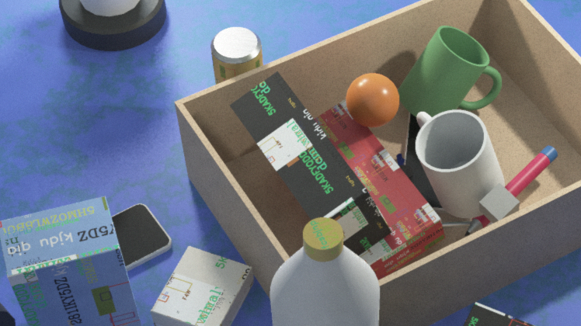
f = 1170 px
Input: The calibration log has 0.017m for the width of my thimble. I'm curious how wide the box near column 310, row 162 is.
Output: 0.059m.
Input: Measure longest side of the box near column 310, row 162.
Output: 0.199m.
